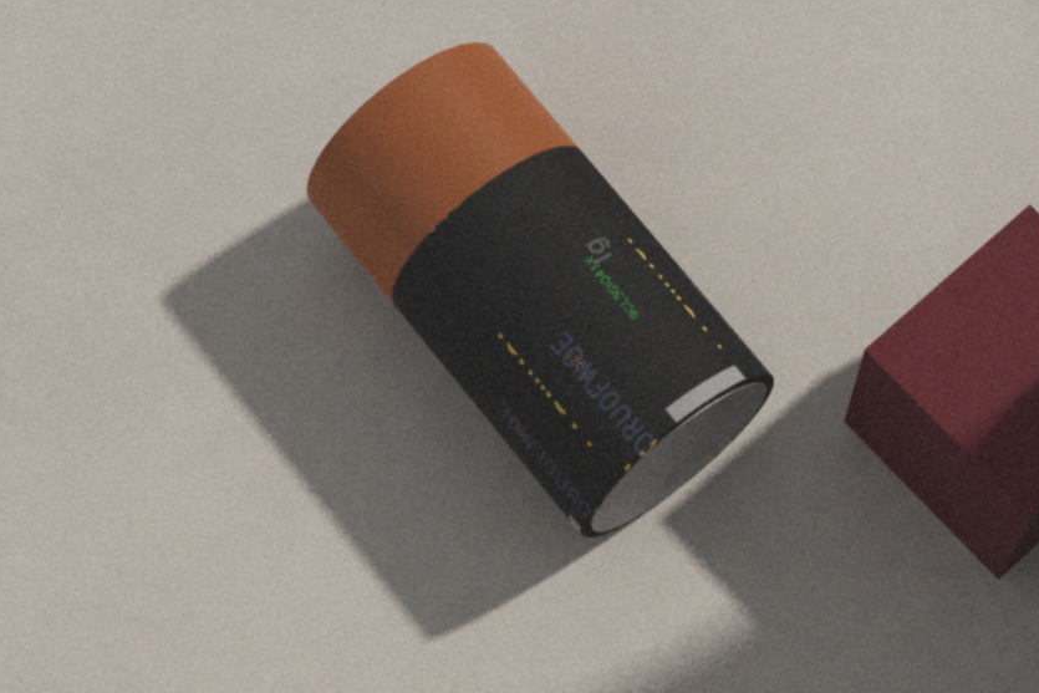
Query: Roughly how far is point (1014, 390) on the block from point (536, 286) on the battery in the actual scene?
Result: Approximately 2.5 in.
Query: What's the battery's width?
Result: I'd put it at 1.3 in.
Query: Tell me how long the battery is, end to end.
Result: I make the battery about 2.6 in.
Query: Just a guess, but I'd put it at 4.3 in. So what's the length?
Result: Around 2.6 in, longest side.
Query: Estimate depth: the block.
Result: Roughly 16 in.
